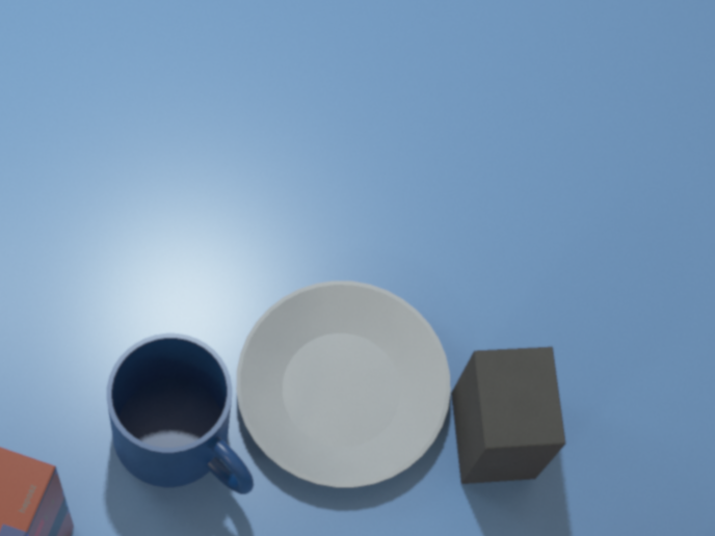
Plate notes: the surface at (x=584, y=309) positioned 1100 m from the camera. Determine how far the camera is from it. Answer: It looks closer to 1149 mm, so I'd double-check that 1100 m.
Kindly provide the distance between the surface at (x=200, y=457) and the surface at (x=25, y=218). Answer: About 239 mm
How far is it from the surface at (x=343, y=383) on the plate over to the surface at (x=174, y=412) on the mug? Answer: About 120 mm
